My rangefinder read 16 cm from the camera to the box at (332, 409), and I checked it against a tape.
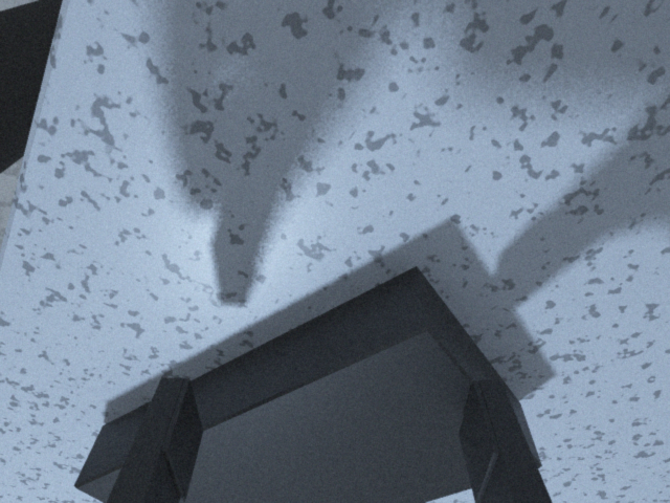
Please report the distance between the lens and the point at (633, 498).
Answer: approximately 24.7 cm
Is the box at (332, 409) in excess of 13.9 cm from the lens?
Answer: yes
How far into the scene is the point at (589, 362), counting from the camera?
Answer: approximately 18.7 cm
